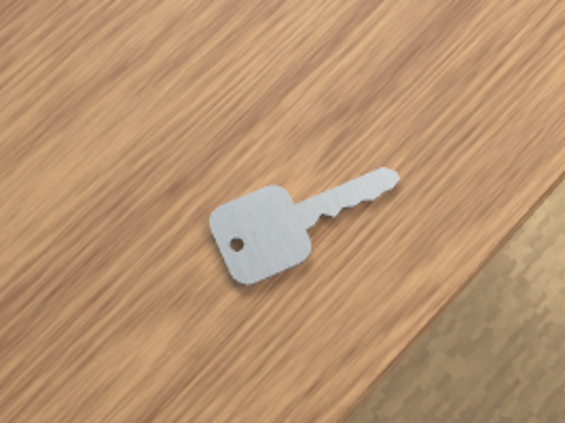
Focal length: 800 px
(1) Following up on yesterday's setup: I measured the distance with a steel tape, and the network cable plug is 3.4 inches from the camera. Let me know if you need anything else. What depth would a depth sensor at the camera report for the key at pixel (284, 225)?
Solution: 9.1 inches
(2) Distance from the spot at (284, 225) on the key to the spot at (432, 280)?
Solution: 1.8 inches
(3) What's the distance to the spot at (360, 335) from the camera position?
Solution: 9 inches
